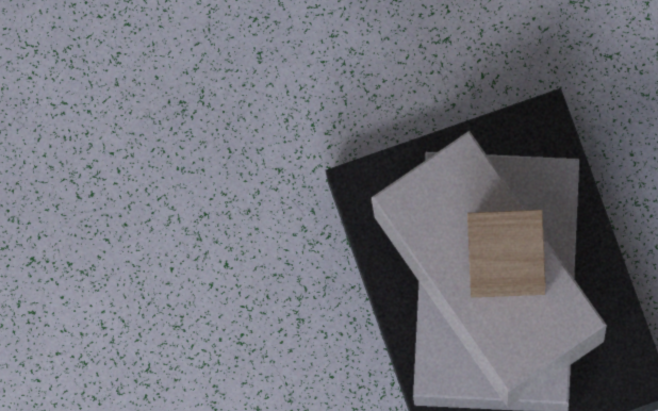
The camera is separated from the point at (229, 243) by 174 cm.
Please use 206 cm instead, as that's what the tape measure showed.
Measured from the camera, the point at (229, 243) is 206 cm away.
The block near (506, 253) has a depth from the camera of 190 cm.
